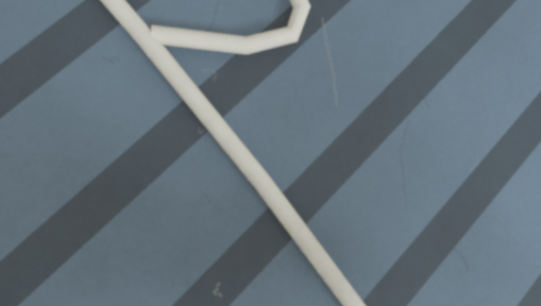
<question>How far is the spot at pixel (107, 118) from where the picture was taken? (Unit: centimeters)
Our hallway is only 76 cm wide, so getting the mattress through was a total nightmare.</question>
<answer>Roughly 14.4 cm.</answer>
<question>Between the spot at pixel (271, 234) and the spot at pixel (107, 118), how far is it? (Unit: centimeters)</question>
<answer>Roughly 4.6 cm.</answer>
